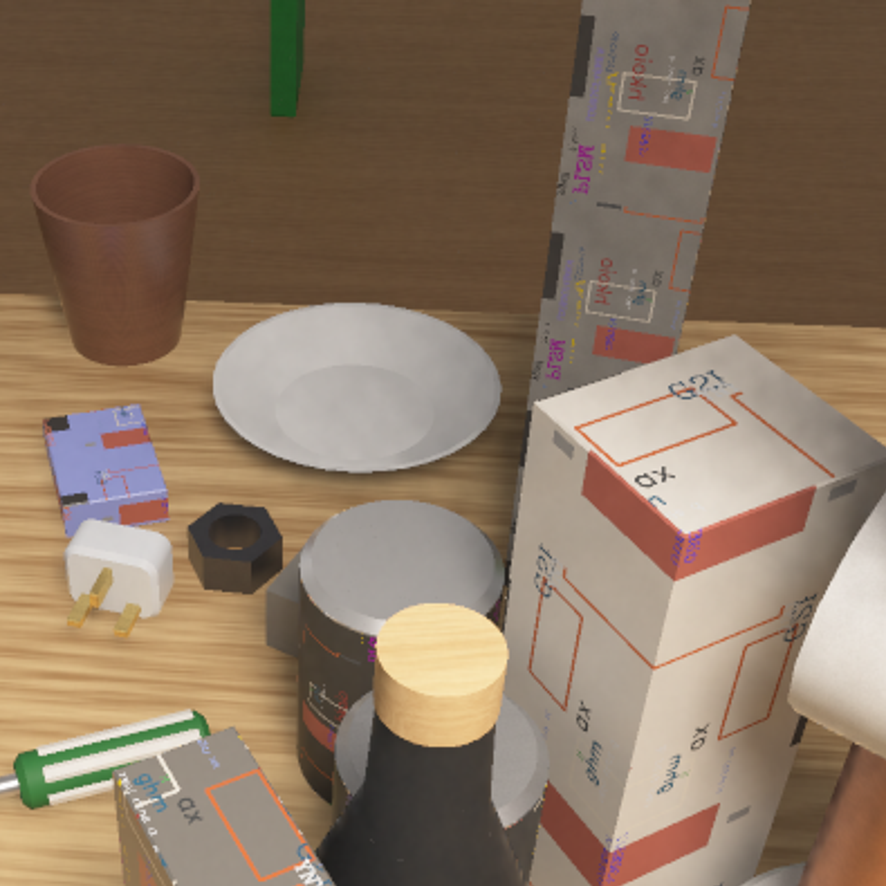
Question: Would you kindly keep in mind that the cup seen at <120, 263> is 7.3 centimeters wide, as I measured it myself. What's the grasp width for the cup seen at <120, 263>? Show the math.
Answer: Real span ≈ 7.3 cm (as stated)
There's nothing to calculate: the width is 7.3 cm.
